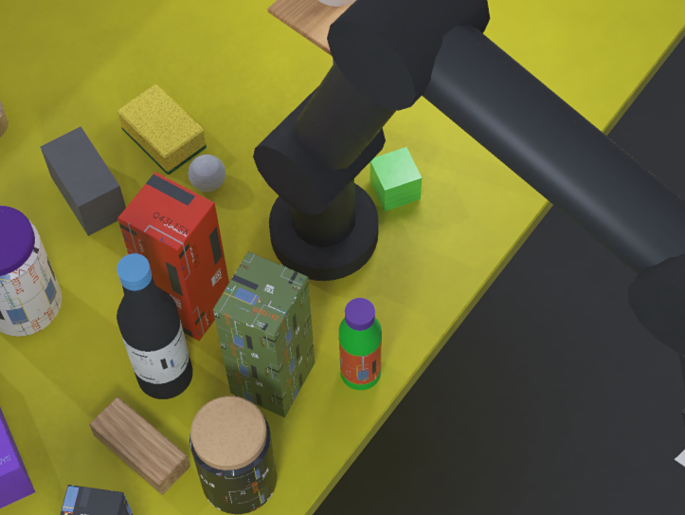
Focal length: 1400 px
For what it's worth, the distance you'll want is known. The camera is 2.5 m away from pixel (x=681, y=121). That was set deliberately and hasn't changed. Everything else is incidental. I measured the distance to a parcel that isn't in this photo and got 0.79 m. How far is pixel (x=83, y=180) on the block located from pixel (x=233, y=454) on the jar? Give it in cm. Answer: 40 cm
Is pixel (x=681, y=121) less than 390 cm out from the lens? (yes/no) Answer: yes
